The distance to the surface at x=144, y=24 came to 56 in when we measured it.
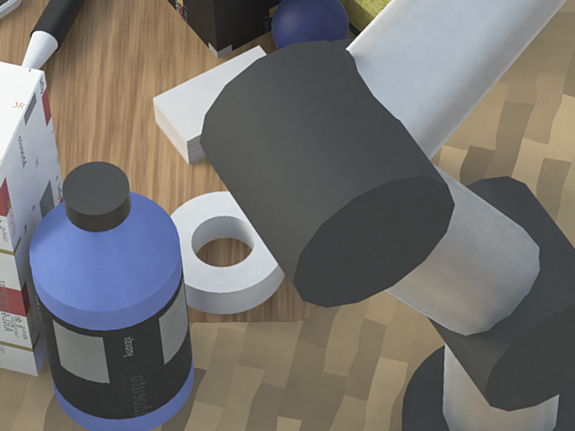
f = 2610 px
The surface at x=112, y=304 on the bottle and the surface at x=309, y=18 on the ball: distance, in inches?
It comes to 10 in.

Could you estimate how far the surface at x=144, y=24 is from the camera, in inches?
That's 56 in.

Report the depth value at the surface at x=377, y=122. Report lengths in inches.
That's 38.9 in.

